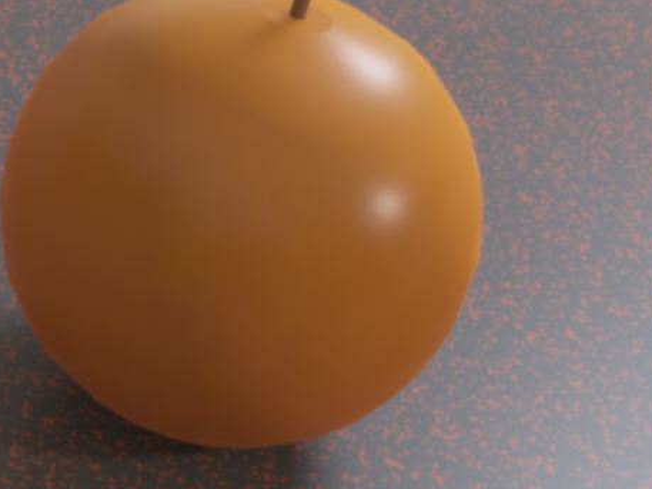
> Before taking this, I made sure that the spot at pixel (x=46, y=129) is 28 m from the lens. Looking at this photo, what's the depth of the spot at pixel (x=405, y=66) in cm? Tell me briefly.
About 29.3 cm.
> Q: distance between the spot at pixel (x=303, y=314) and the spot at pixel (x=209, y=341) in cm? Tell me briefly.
1.4 cm or so.
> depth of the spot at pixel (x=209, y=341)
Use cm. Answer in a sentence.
I'd say 27.6 cm.
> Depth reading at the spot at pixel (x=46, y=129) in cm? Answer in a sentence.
About 28.5 cm, going by the photo. Is 28 m a typo?
